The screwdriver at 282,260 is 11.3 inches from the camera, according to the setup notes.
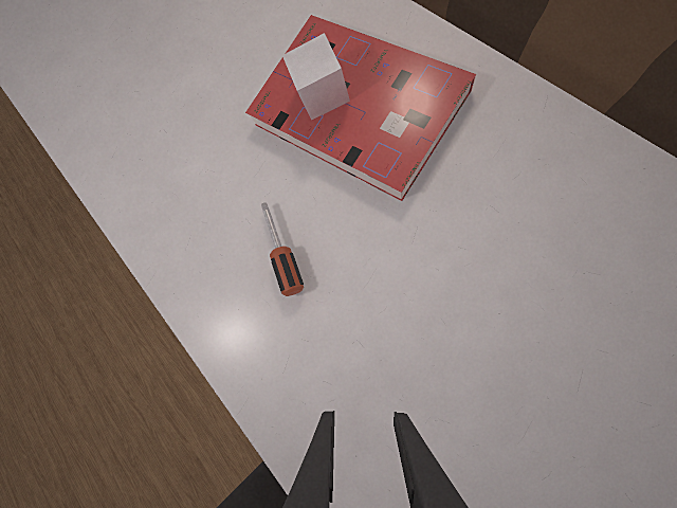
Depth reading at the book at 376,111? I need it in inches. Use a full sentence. The range from the camera to the book at 376,111 is 11.7 inches.
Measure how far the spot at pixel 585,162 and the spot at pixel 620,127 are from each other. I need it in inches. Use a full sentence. Between the spot at pixel 585,162 and the spot at pixel 620,127, the distance is 1.7 inches.
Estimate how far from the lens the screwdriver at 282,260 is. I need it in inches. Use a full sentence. The camera sees the screwdriver at 282,260 at a depth of 11.3 inches.
